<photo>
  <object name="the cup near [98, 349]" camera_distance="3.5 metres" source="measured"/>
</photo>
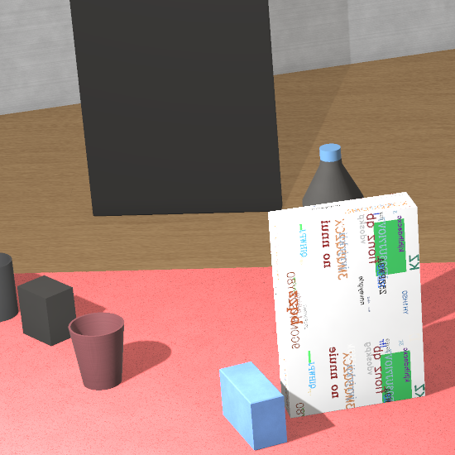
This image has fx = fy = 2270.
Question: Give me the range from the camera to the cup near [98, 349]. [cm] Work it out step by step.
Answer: Distance from the camera ≈ 350.0 cm (given)
Answer: 350.0 cm
